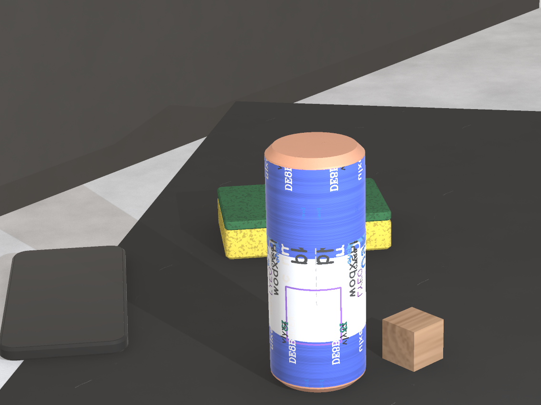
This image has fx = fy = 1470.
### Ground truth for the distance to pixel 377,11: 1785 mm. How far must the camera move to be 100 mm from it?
1685 mm

